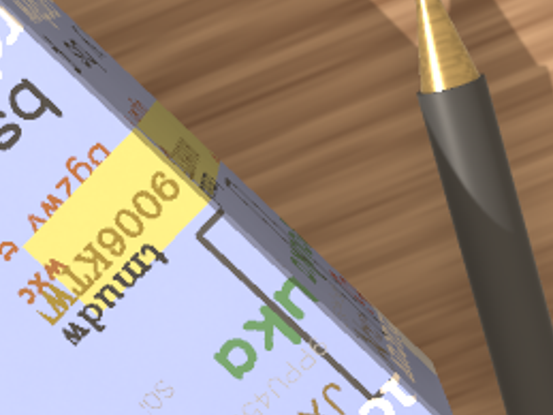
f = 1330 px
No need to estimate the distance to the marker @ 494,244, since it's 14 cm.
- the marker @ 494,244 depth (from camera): 14 cm
